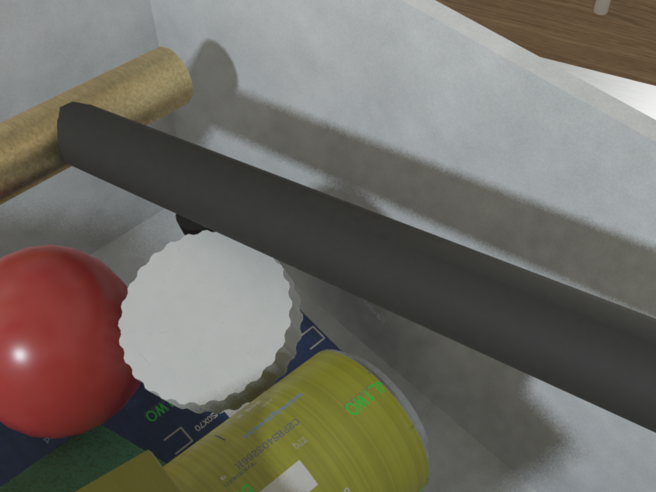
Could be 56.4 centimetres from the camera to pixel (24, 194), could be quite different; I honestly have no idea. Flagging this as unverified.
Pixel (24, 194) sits 44.1 centimetres from the camera.
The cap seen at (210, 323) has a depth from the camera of 27.7 centimetres.
